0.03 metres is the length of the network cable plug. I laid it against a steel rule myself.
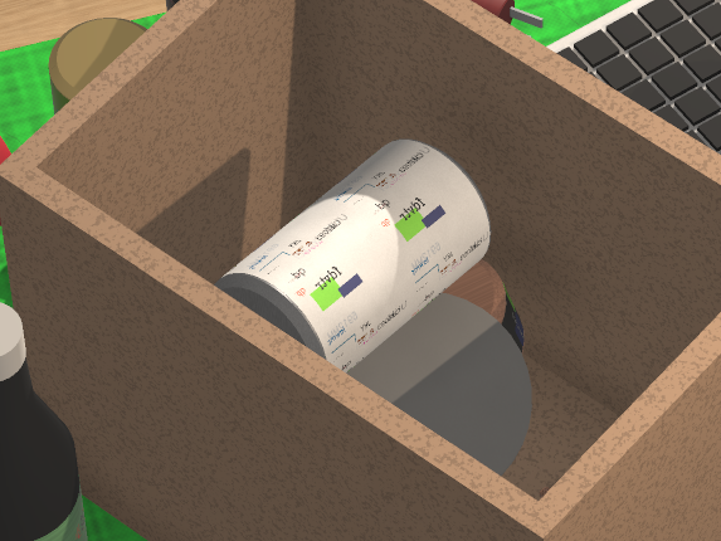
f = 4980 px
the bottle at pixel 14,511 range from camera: 2.12 metres
